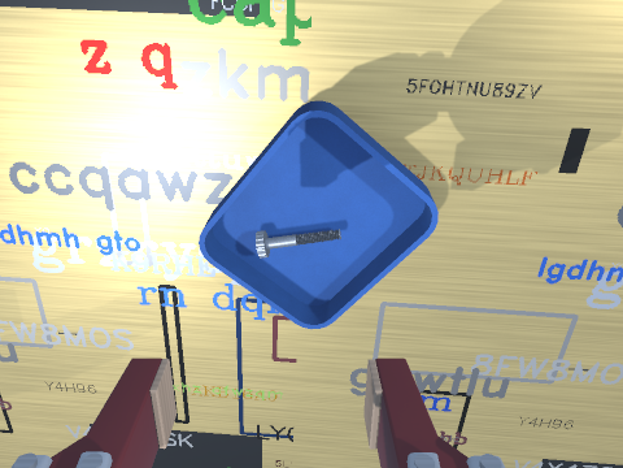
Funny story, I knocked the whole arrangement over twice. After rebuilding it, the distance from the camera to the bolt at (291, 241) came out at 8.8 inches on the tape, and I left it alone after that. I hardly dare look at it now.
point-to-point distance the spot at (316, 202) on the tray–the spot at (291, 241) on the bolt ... 0.9 inches
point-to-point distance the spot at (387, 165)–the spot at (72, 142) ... 5.7 inches
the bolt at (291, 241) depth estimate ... 8.8 inches
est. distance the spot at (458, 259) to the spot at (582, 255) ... 2.3 inches
